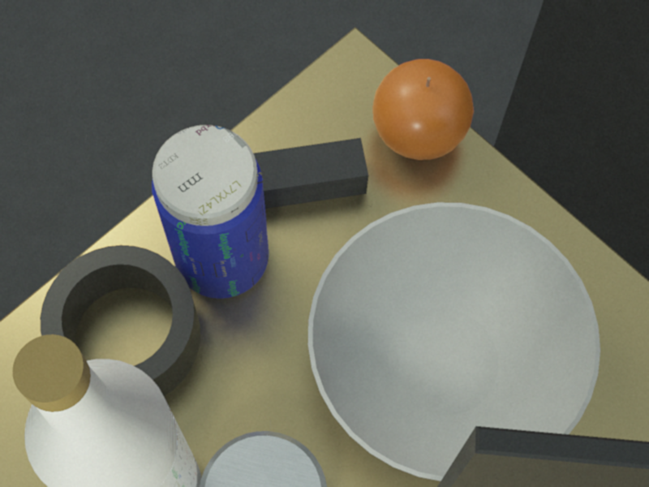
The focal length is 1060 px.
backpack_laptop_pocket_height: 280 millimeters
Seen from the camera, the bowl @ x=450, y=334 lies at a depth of 773 millimeters.
